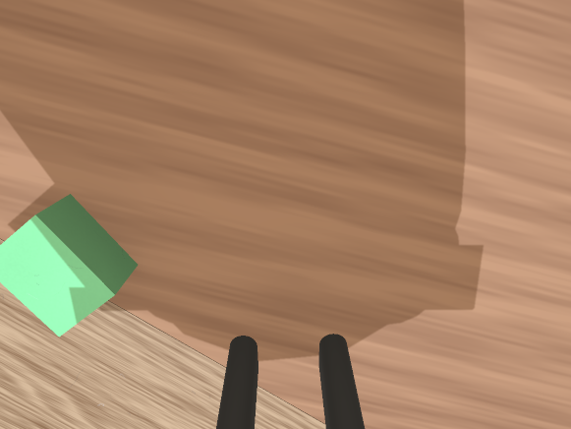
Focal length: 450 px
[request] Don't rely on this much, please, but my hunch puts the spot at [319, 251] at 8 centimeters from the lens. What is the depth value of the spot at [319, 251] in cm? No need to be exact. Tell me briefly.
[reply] It's about 14 centimeters away.
